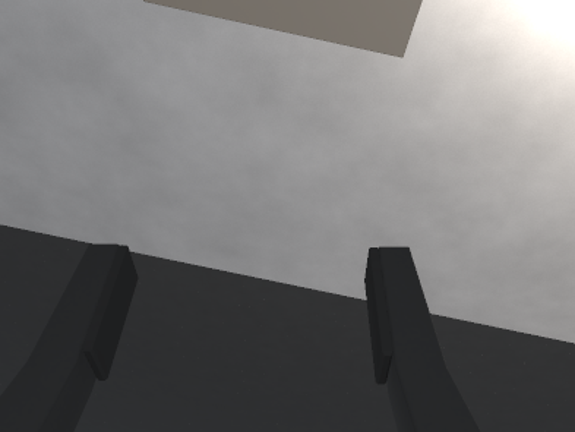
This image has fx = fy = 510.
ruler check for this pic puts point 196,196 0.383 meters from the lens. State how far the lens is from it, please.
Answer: The depth is 0.383 meters.
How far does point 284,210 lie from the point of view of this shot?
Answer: 0.378 meters.
